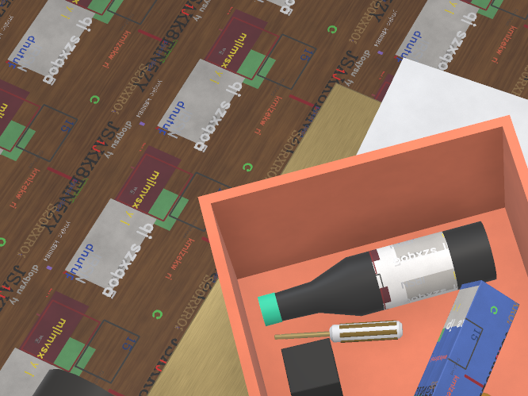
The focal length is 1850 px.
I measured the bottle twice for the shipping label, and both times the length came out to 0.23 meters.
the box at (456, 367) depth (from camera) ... 1.7 meters.
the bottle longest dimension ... 0.23 meters.
